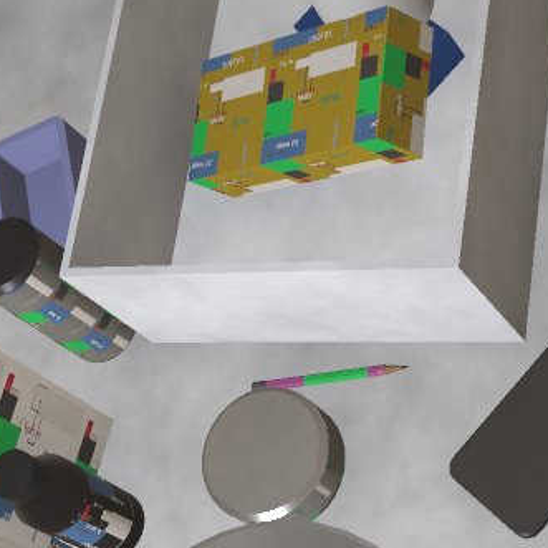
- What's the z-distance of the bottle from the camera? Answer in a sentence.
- The camera is 1040 mm from the bottle.
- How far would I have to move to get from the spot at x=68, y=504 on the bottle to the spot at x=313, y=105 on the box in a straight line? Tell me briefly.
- Close to 285 mm.
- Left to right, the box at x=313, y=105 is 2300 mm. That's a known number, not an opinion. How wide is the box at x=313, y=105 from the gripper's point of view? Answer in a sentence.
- 2300 mm can't be right. It looks like about 94 mm.
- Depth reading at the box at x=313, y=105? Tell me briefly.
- 1081 mm, roughly.
